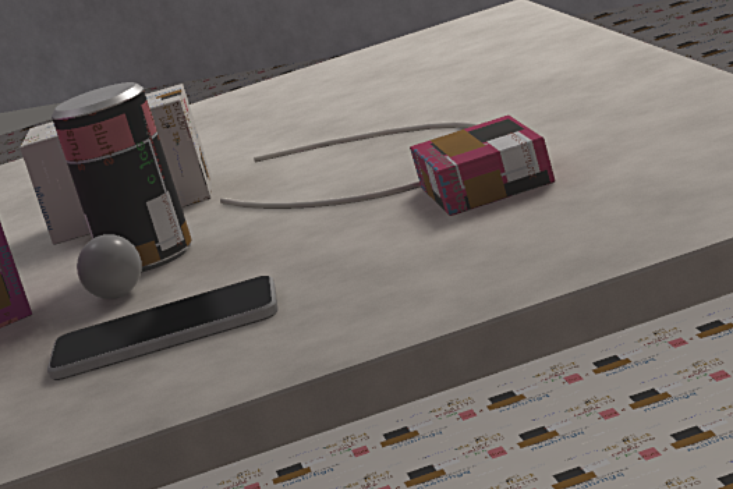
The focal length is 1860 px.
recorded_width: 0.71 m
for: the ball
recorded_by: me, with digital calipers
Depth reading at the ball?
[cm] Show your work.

0.71 m can't be right, so I'll go by the picture.
True span ≈ 4.2 cm
Opposite edges: (77, 267), (141, 267)
Apparent span = 141 - 77 = 64 px
Distance from the camera = focal length · true span / apparent span = 1860 · 4.2 / 64 = 122.1 cm
